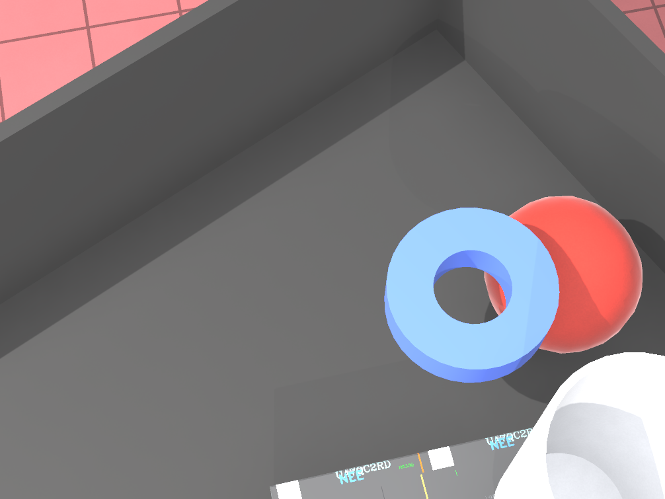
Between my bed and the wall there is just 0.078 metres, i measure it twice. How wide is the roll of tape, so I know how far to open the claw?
0.069 metres.

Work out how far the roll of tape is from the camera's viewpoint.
0.503 metres.

